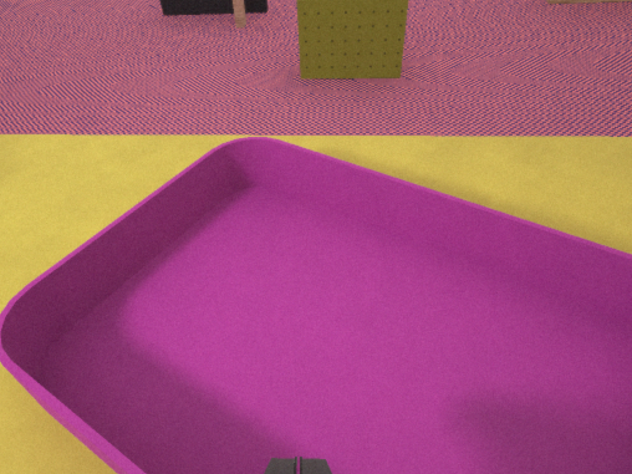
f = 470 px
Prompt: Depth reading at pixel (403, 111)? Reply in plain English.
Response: 191.9 cm from the camera.

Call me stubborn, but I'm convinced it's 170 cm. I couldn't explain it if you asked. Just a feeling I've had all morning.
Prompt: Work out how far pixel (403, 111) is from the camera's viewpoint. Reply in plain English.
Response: 191.9 cm from the camera.

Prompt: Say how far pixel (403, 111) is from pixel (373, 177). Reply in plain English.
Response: My estimate is 172.8 cm.

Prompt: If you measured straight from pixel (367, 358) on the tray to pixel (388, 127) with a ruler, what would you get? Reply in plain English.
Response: About 168.6 cm apart.

